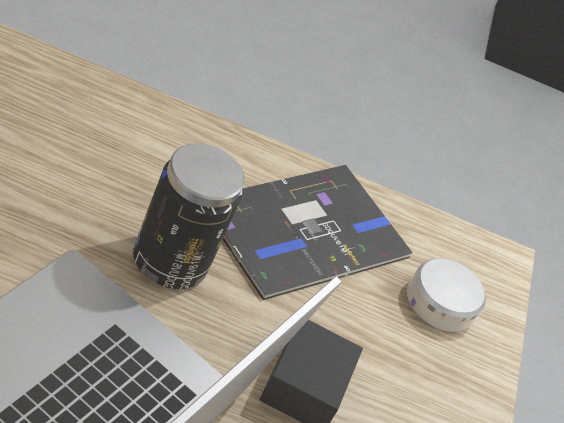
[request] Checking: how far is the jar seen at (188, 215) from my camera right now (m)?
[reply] It's roughly 1.28m from the lens.
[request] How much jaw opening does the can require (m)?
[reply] My estimate is 0.08m.
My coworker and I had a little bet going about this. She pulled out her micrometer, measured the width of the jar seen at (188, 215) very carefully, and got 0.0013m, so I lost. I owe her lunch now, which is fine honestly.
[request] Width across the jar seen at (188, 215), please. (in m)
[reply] 0.0013m can't be right. It looks like about 0.08m.
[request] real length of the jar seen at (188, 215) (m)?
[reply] I'd put the jar seen at (188, 215) at 0.16m.
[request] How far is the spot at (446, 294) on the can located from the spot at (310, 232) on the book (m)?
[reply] Approximately 0.17m.
